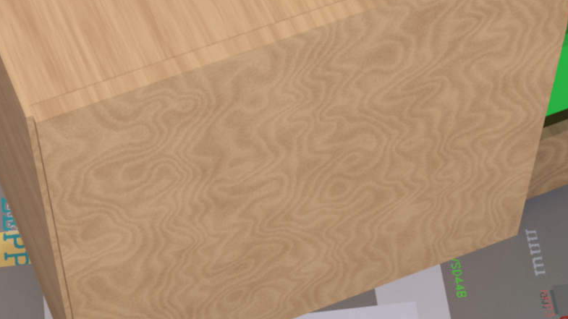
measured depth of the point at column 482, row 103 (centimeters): 109.8
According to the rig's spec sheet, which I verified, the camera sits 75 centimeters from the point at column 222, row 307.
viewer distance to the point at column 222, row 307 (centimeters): 75
